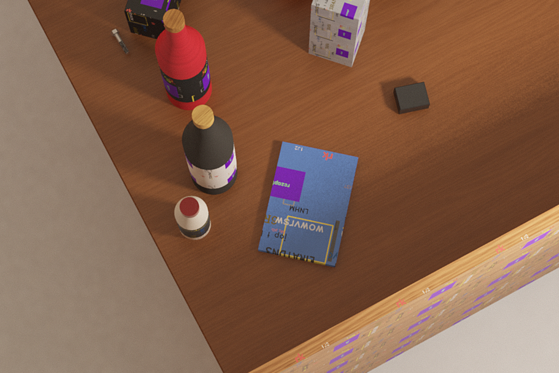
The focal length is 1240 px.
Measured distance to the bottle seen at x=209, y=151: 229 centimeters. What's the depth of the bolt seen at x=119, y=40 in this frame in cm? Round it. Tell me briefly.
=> 262 centimeters from the camera.
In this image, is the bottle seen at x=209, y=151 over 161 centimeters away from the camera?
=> yes
